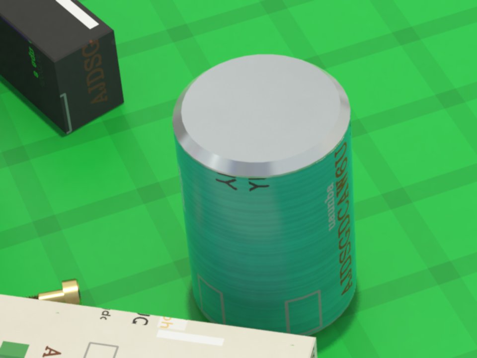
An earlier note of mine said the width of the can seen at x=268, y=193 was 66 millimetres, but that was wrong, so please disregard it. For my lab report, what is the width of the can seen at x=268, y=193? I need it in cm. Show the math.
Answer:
Distance ≈ 85.2 cm
Opposite edges: (181, 198), (353, 192)
Apparent size = sqrt((353 - 181)^2 + (198 - 192)^2) = 172 px
Focal length ≈ 2010 px
Physical size = distance * apparent size / focal length = 85.2 * 172 / 2010 = 7.3 cm
